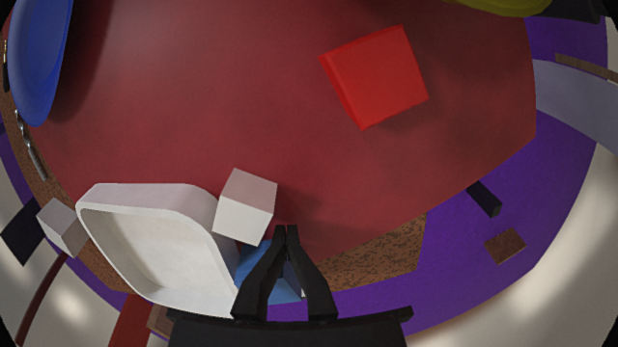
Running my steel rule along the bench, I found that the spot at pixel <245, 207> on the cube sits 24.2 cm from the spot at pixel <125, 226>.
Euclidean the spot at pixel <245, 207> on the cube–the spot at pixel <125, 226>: 24.2 cm
